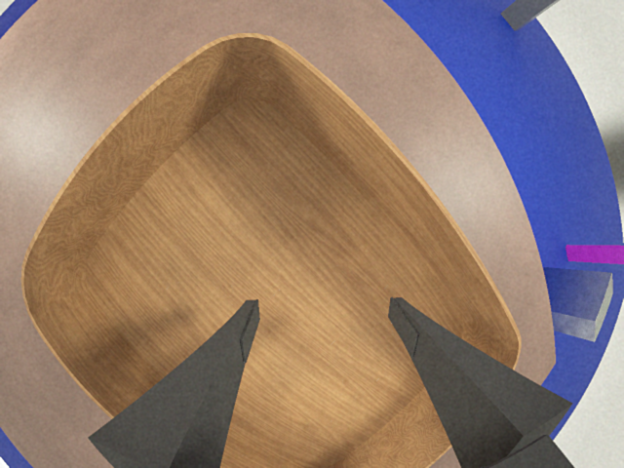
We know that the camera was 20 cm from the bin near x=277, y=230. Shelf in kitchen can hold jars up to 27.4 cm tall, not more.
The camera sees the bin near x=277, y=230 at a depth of 20 cm.
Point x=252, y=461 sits 16 cm from the camera.
